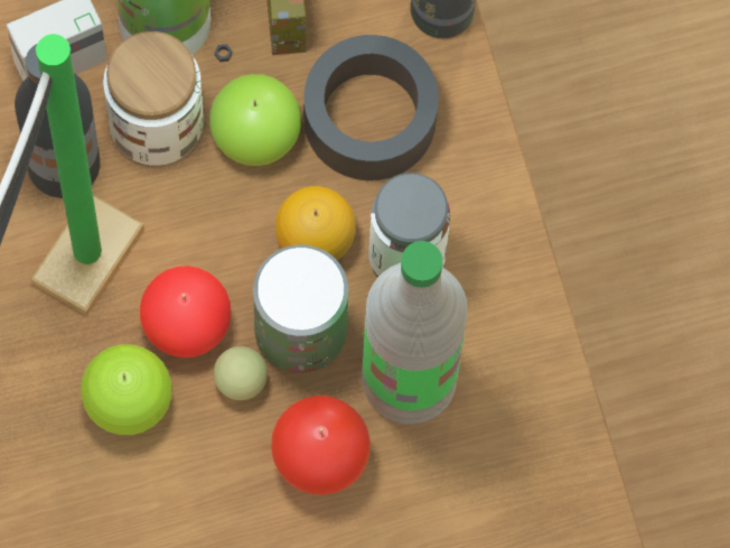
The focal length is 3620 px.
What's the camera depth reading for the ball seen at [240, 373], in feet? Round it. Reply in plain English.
Somewhere near 9ft.
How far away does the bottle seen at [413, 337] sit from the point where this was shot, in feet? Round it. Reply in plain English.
About 9ft from the camera.
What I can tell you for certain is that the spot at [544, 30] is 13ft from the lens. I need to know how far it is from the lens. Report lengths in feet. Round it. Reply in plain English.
13ft from the camera.
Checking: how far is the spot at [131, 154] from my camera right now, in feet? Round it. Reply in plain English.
That's 10ft.
